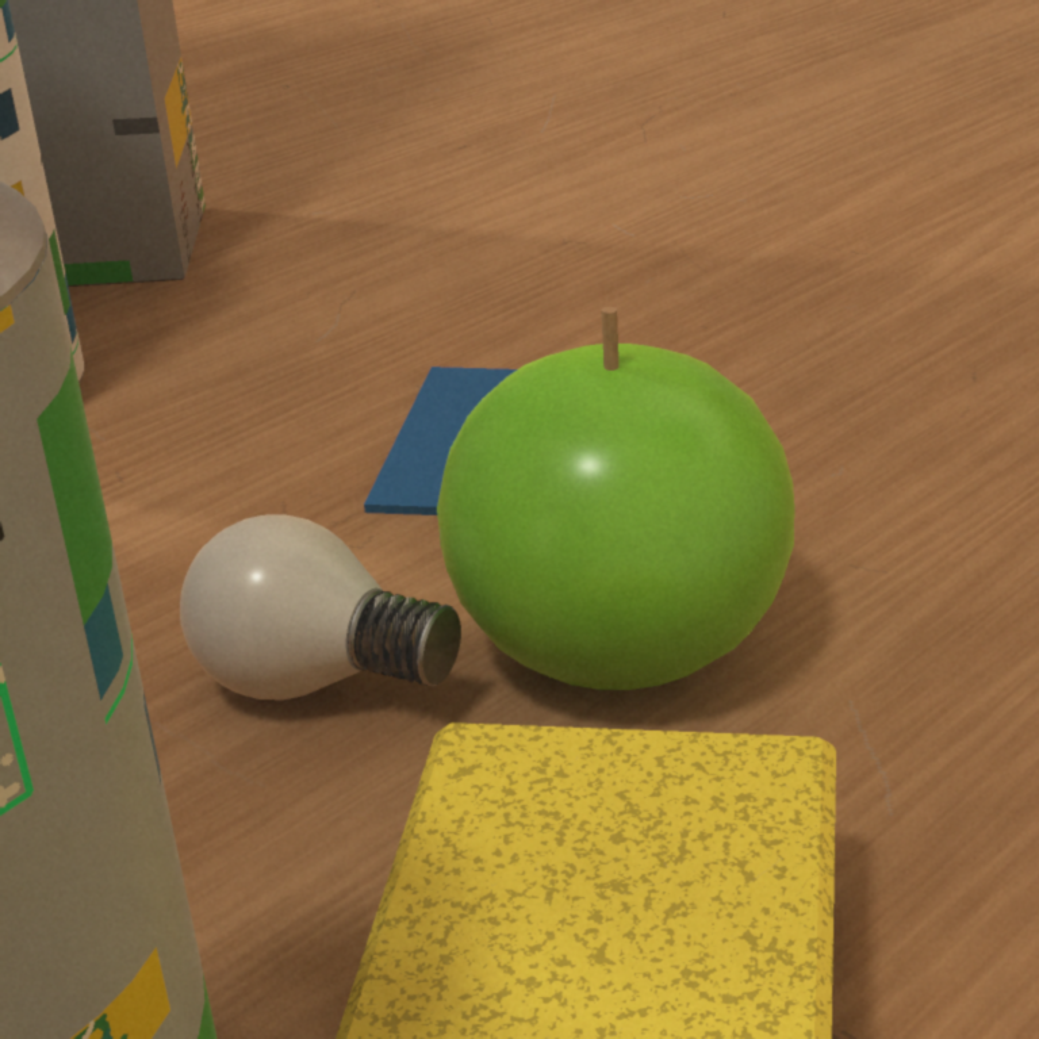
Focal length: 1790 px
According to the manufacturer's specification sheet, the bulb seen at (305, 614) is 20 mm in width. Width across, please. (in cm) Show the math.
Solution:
Actual span = 2.0 cm (your figure)
Answer: 2.0 cm
